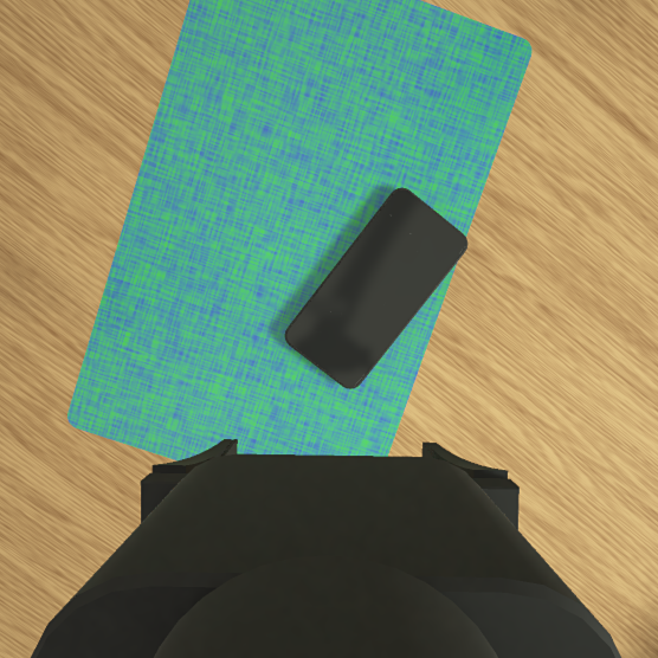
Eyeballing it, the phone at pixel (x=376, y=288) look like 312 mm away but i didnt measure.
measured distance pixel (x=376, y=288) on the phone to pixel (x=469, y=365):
98 mm.
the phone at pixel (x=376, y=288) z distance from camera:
252 mm.
